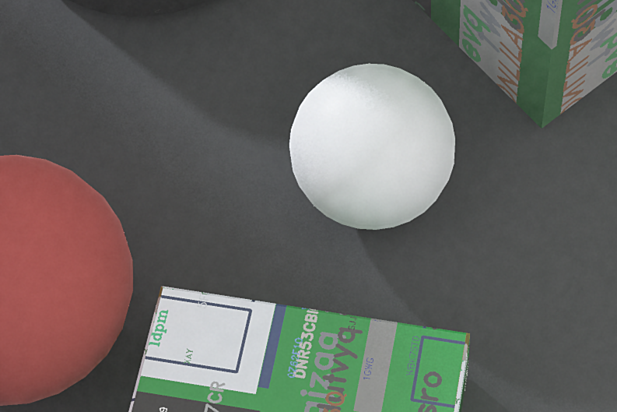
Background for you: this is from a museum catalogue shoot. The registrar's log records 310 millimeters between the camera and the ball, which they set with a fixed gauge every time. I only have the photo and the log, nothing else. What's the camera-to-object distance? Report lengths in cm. 31 cm
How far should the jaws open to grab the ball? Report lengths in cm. ~3.2 cm
